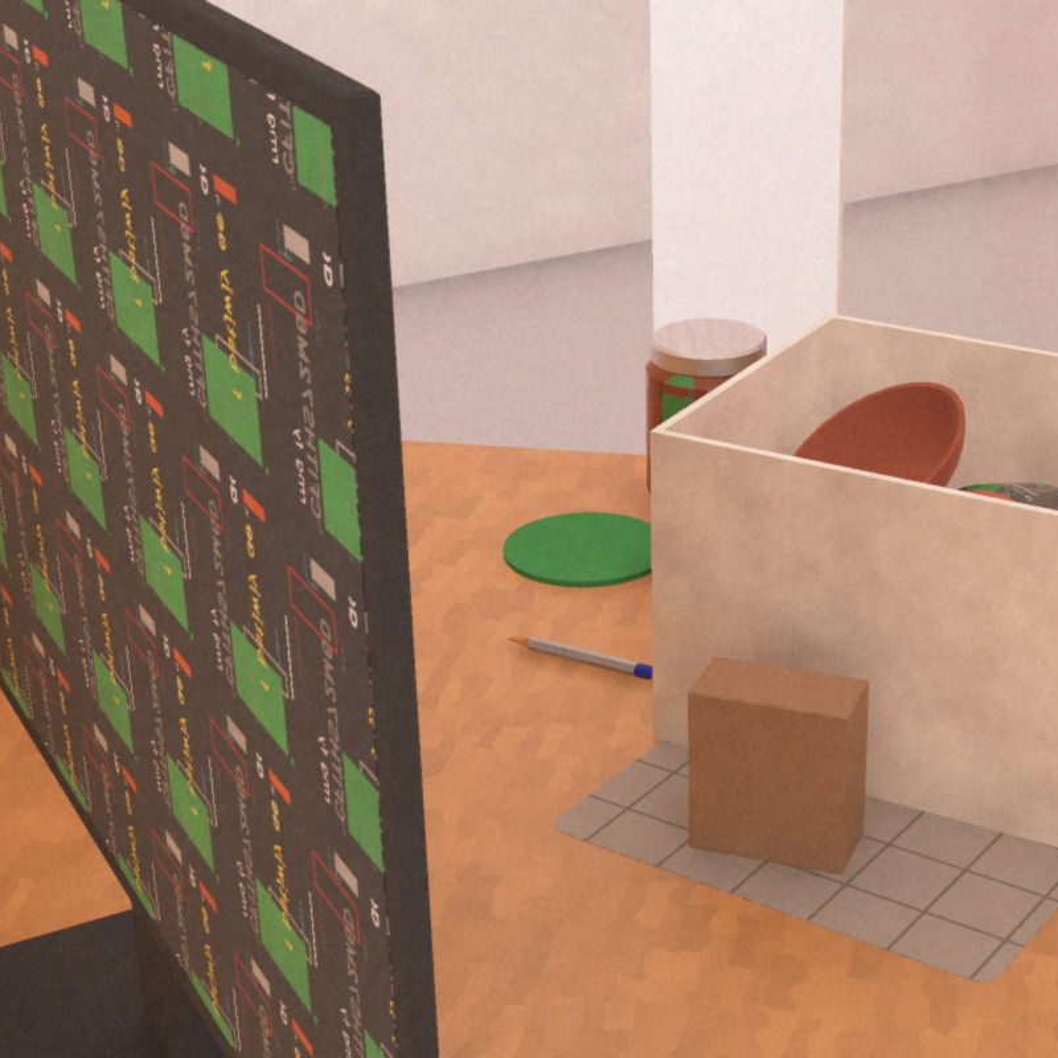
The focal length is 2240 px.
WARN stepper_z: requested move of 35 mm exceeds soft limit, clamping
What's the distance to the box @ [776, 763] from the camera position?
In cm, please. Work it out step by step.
Physical span ≈ 8.2 cm
Opposite edges: (688, 751), (865, 778)
Span in pixels = √((865 - 688)² + (778 - 751)²) = 179 px
Depth = focal length × physical span / span in pixels = 2240 × 8.2 / 179 = 102.6 cm
